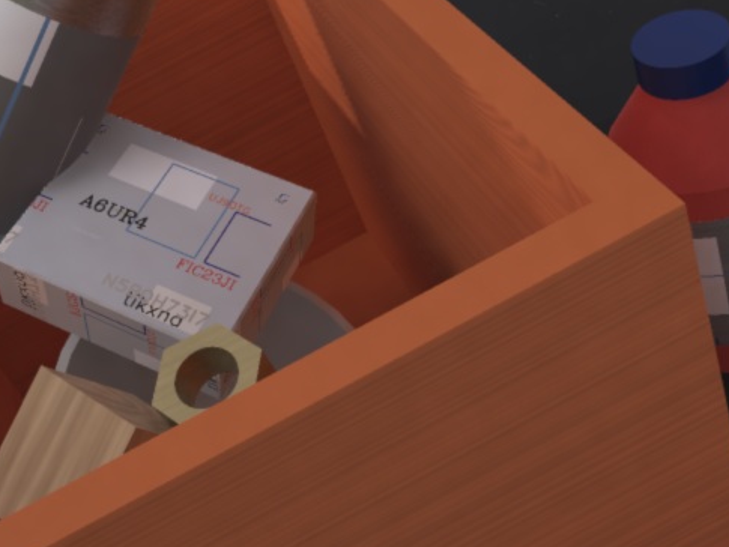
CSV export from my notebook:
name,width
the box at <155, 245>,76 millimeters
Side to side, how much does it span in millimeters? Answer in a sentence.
No need to estimate: it's 76 millimeters.

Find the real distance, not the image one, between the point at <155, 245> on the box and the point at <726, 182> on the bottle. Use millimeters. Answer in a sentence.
I get 182 millimeters.

